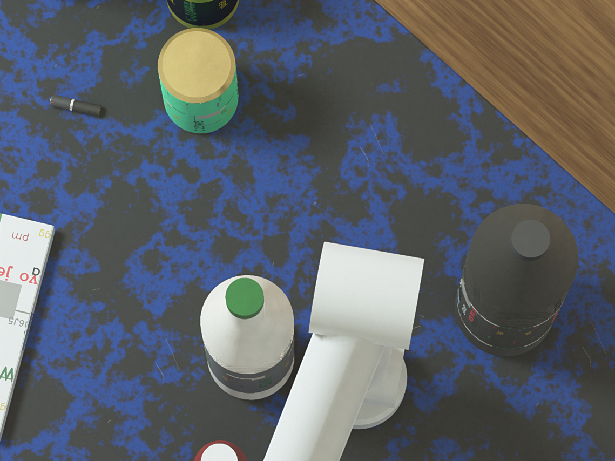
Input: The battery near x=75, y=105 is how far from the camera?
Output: 8.9 ft
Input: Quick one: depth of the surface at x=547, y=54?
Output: 12 ft
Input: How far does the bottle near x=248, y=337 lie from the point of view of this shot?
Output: 8 ft
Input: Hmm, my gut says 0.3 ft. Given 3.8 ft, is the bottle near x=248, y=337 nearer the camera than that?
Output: nope
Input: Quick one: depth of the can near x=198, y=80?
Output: 8.5 ft
